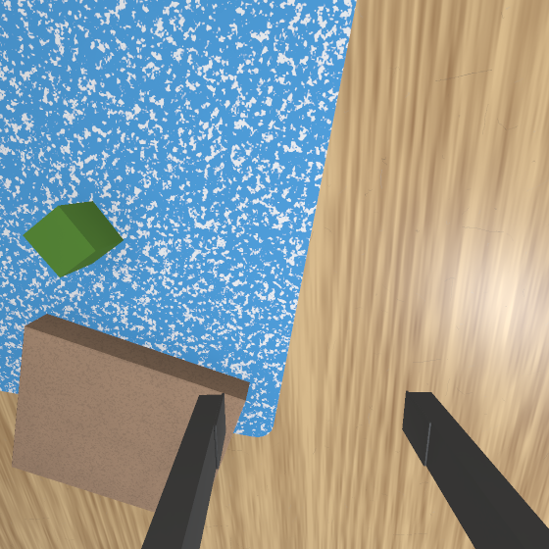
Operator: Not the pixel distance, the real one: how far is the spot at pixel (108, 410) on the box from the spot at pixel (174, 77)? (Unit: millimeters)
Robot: approx. 241 millimeters
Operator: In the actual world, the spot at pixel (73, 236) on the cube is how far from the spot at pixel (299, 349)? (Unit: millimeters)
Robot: approx. 173 millimeters
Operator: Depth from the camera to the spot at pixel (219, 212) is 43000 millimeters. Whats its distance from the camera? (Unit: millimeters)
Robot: It looks closer to 211 millimeters, so I'd double-check that 43000 millimeters.
